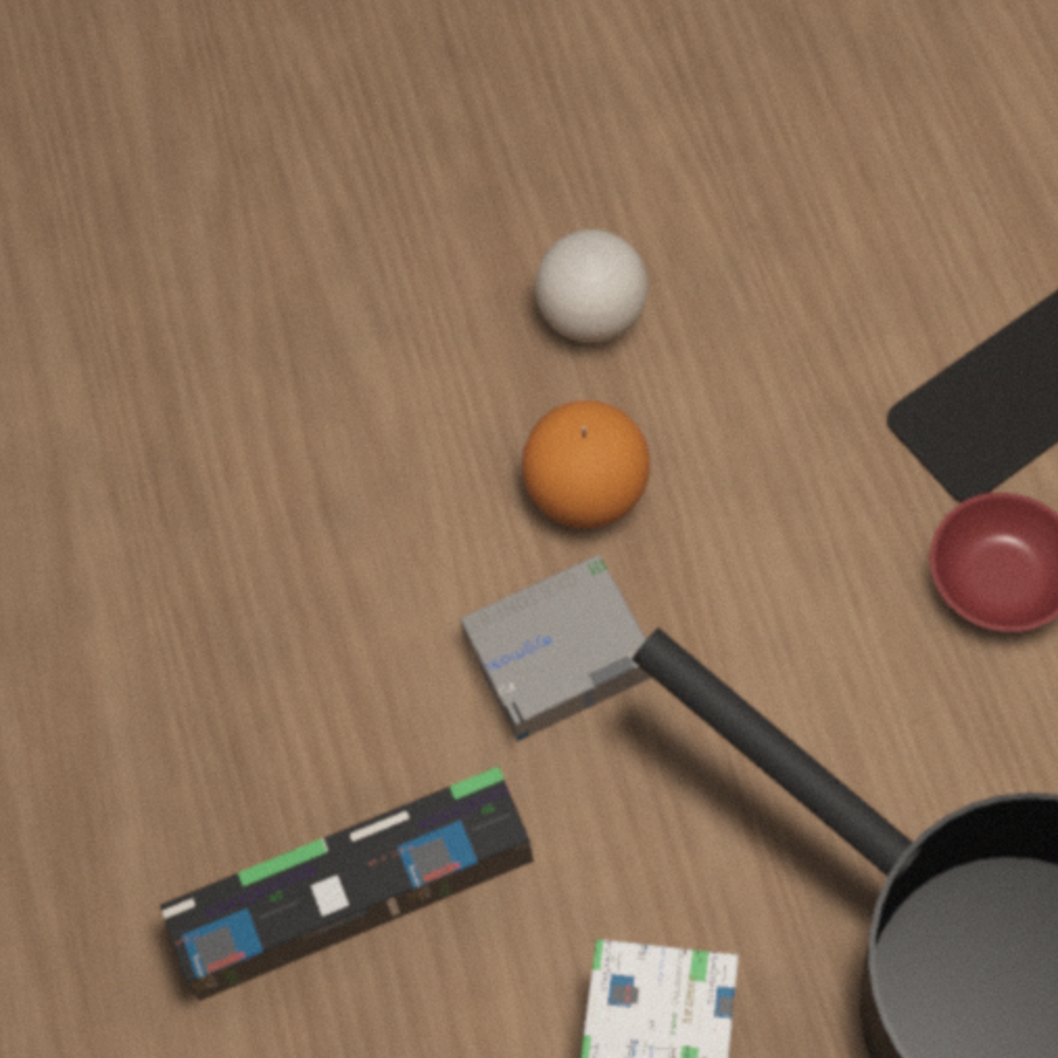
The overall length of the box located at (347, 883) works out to 19 cm.
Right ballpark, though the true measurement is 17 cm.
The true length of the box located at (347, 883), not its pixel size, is 17 cm.
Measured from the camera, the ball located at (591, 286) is 123 cm away.
